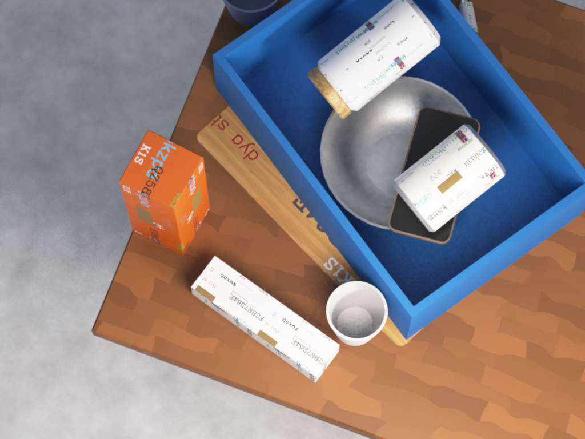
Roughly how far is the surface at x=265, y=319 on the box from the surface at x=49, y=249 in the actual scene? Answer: Approximately 0.78 m.
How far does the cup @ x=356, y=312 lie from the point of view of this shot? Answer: It's 2.48 m away.
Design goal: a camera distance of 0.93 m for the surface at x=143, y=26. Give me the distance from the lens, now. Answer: The depth is 3.24 m.
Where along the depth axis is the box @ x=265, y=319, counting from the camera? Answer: It's 2.44 m away.
